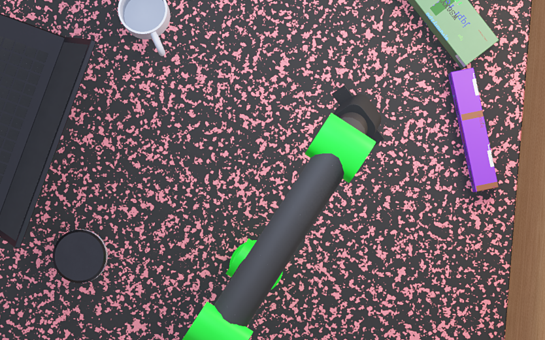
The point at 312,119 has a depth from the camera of 3m.
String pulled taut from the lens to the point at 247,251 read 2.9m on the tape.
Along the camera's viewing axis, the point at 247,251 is 2.9m out.
